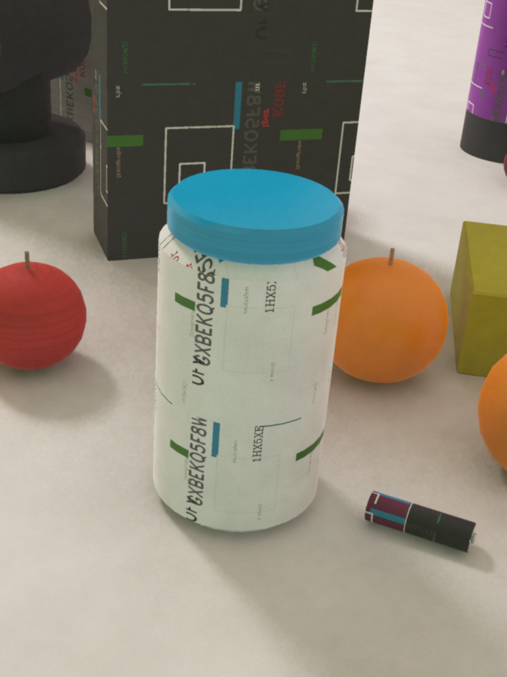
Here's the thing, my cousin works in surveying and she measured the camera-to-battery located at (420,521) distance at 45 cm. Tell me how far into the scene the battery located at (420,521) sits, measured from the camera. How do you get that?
Distance ~ 45.0 cm (from the question)
There's nothing to calculate: the depth is 45.0 cm.
